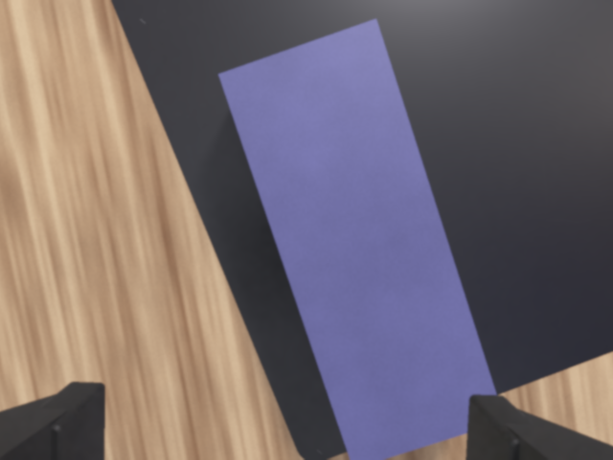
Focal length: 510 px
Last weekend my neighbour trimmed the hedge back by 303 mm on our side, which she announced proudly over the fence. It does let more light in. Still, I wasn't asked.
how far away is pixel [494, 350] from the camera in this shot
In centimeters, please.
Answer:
21.7 centimeters
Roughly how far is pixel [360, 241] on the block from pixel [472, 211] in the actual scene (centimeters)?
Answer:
6.6 centimeters
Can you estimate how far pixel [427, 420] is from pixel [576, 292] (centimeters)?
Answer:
8.9 centimeters
